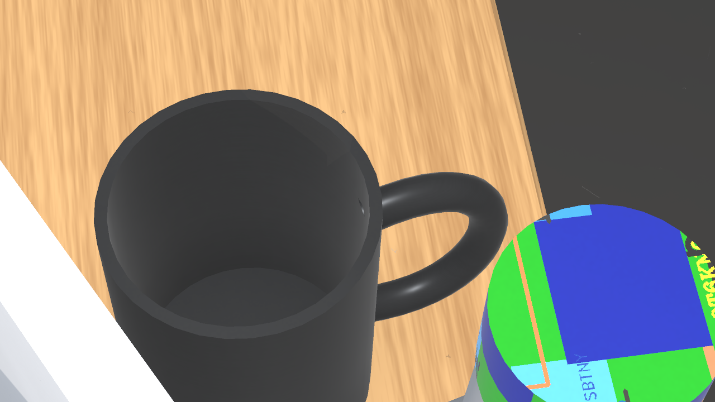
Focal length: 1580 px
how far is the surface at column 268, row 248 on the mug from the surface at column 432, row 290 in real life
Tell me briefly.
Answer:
About 49 mm, straight-line.
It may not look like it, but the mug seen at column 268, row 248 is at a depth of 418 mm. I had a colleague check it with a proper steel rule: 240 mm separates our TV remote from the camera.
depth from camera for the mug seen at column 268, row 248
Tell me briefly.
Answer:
No need to estimate: it's 418 mm.
